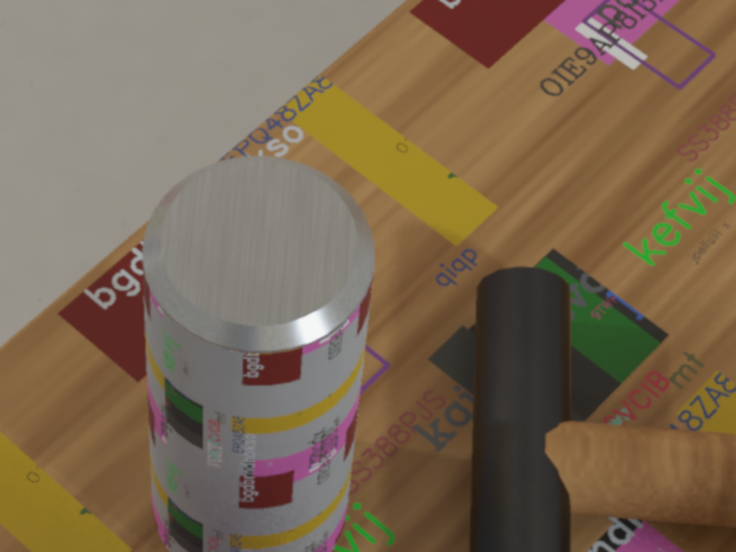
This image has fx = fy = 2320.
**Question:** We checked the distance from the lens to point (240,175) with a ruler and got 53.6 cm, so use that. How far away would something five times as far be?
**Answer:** 268 cm

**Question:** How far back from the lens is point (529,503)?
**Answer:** 61.6 cm

